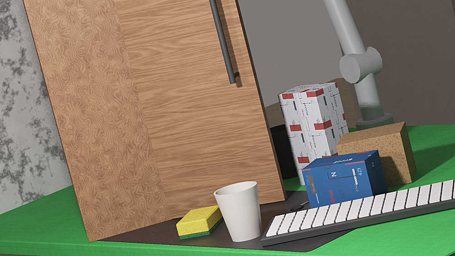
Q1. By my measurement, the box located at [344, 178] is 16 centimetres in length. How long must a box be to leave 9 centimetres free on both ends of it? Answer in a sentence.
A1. It works out to 34 centimetres.

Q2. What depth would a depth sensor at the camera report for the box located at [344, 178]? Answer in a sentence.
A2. The distance between the lens and the box located at [344, 178] is 329 centimetres.

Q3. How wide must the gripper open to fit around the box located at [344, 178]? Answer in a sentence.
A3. The box located at [344, 178] measures 10 centimetres across.

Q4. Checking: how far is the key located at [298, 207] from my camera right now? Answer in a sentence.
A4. Along the camera's viewing axis, the key located at [298, 207] is 340 centimetres out.

